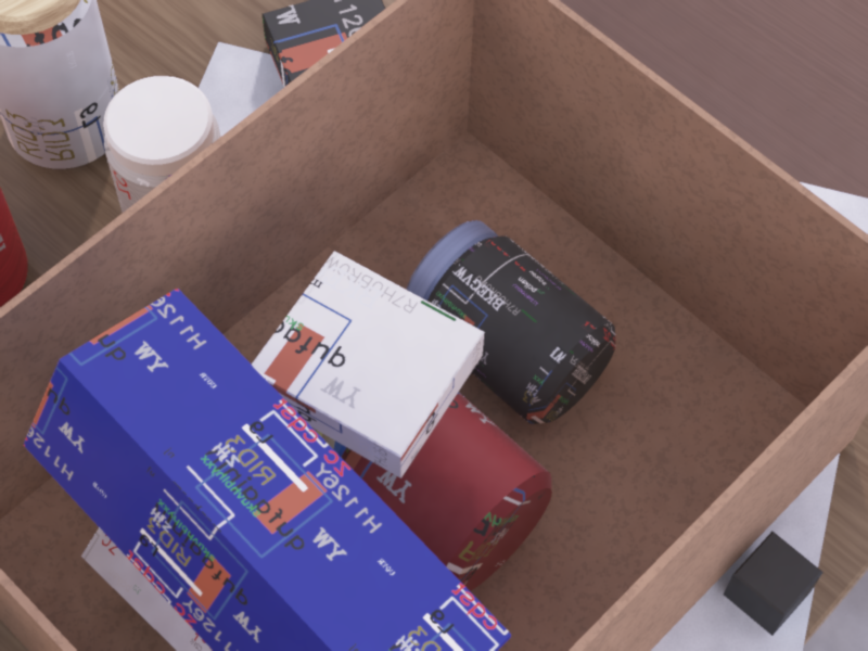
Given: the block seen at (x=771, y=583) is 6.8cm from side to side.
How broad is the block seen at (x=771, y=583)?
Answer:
6.8cm
